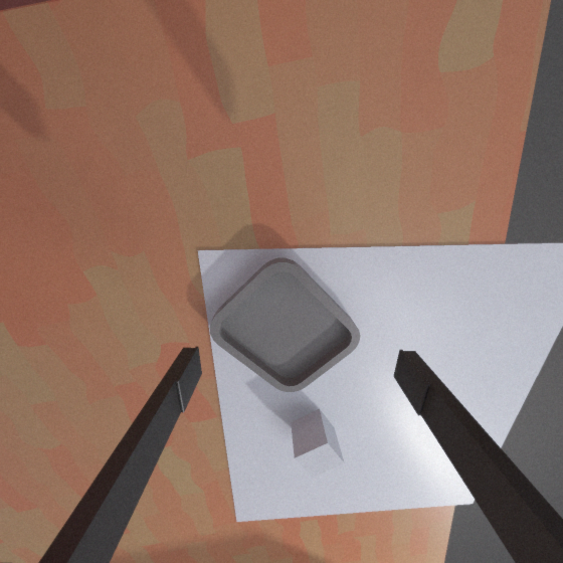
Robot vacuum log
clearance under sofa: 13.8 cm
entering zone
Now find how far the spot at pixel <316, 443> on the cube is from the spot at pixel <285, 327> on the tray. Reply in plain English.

A string stretched from the spot at pixel <285, 327> on the tray to the spot at pixel <316, 443> on the cube would measure 11.3 cm.

